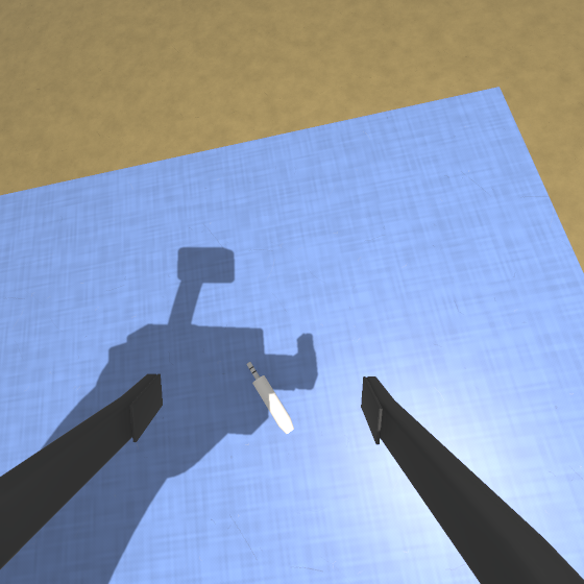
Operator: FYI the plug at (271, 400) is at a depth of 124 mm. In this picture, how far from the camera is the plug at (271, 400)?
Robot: From what you told me, 124 mm.
